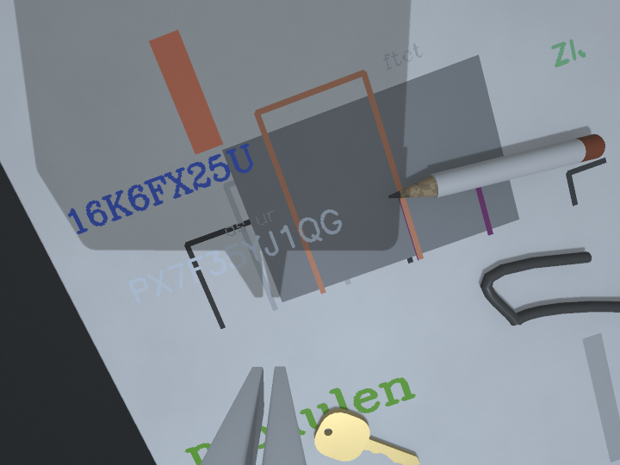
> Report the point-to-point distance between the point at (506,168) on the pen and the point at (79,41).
Approximately 17.4 cm.
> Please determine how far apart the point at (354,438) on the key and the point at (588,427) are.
Estimated: 11.6 cm.
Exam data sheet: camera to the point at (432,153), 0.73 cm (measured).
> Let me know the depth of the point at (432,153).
I think there's been a mix-up: it looks like 14 cm, not 0.73 cm.
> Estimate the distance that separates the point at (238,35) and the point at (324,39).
It's about 3.4 cm.
